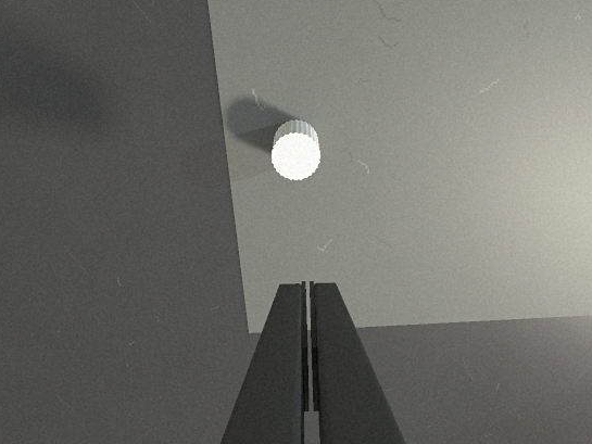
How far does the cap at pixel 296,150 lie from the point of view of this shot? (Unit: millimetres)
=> 156 millimeters
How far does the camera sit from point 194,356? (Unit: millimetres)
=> 215 millimeters
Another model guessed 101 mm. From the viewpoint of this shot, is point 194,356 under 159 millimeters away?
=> No
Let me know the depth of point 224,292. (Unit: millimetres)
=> 201 millimeters
